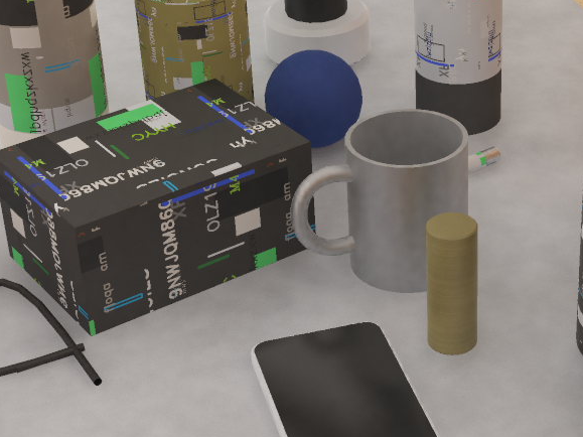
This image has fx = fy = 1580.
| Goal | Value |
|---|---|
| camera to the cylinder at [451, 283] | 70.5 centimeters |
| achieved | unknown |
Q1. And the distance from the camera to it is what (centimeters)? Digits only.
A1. 84.8

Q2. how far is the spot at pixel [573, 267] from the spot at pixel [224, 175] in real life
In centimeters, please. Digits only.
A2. 21.7

